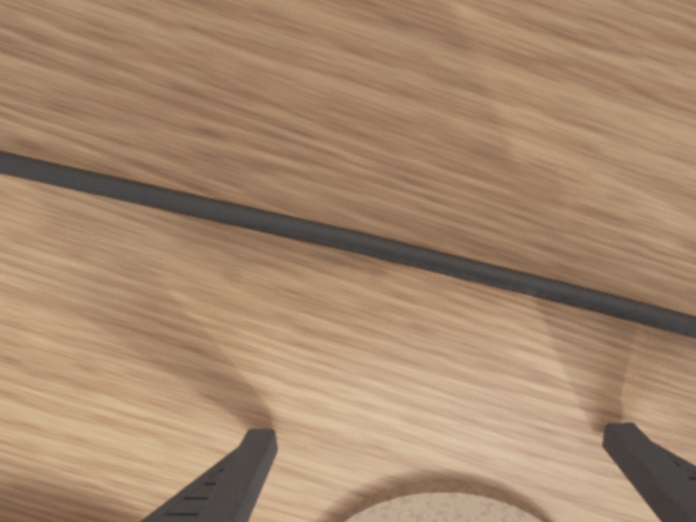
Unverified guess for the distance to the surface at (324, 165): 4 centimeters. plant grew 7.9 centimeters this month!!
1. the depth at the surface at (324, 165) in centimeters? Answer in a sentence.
It's roughly 8.6 cm from the lens.
